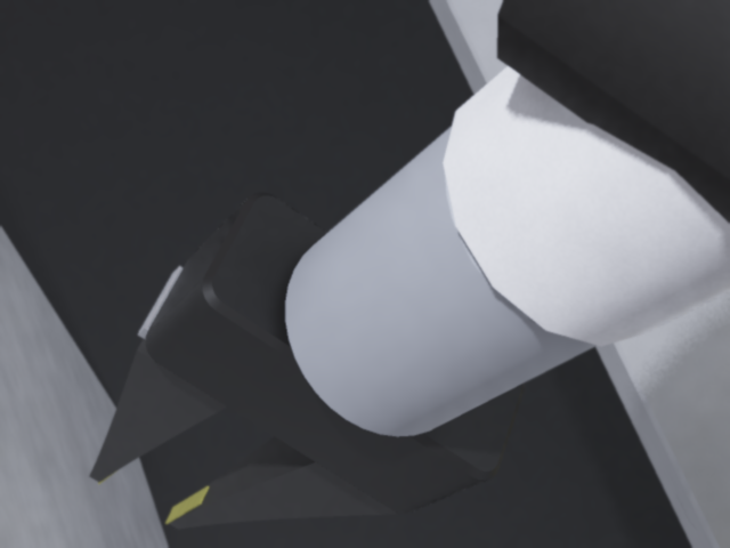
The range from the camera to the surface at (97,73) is 160 cm.
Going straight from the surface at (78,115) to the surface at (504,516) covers 76 cm.
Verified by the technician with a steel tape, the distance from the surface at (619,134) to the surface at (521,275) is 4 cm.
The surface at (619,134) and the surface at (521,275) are 4 cm apart.
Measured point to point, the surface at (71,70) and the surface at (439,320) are 158 cm apart.
